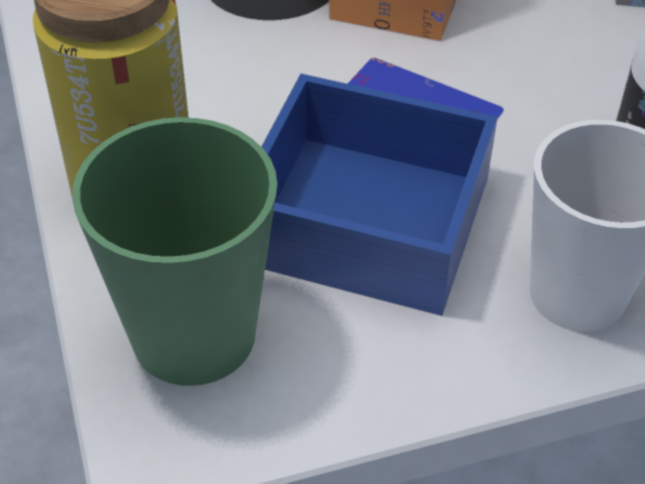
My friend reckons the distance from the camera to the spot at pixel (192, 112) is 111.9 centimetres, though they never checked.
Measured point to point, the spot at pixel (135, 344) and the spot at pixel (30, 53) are 24.5 centimetres apart.
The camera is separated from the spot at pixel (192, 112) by 63.2 centimetres.
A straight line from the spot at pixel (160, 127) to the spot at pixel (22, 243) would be 98.5 centimetres long.
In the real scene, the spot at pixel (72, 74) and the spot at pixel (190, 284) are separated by 11.9 centimetres, point to point.
